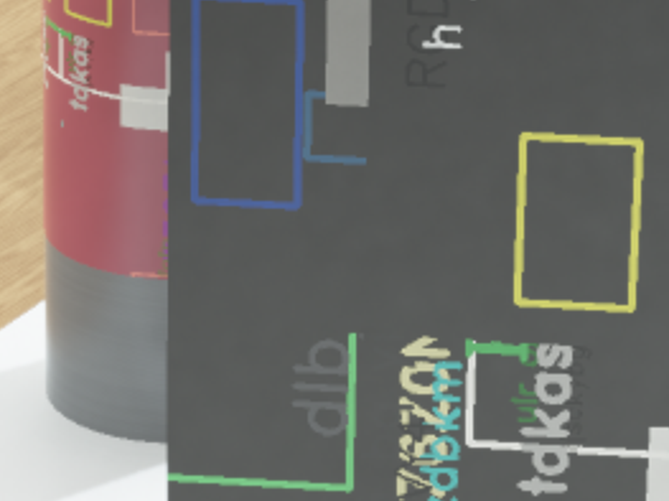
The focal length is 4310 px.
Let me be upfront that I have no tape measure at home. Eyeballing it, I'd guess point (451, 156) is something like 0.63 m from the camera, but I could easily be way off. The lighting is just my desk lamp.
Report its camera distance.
About 0.822 m.
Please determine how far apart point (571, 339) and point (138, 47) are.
About 0.143 m.
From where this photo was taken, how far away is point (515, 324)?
0.834 m, roughly.
